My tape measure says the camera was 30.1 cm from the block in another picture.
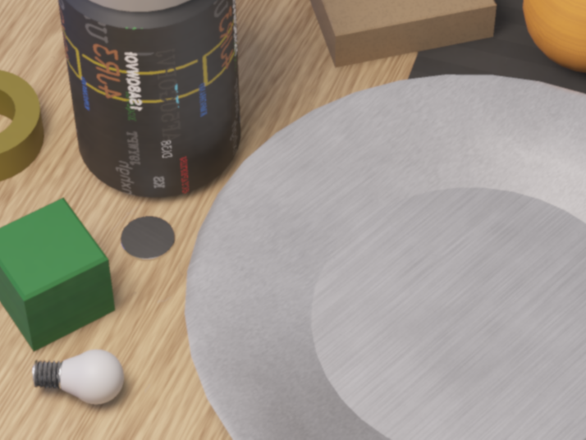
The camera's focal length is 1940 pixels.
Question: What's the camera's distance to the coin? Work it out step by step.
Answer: Real size ≈ 2.4 cm
Endpoints: (121, 238), (174, 238)
Size in pixels = 174 − 121 = 53 px
Distance from the camera = focal length × real size / size in pixels = 1940 × 2.4 / 53 = 87.8 cm
